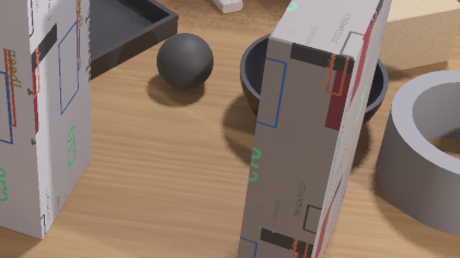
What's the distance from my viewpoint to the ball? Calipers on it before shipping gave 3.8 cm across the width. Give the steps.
Physical span = 3.8 cm (as stated)
Edge pixels: (157, 61), (213, 61)
Span in pixels = 213 − 157 = 56 px
Focal length ≈ 950 px
Depth = focal length × physical span / span in pixels = 950 × 3.8 / 56 = 64.5 cm
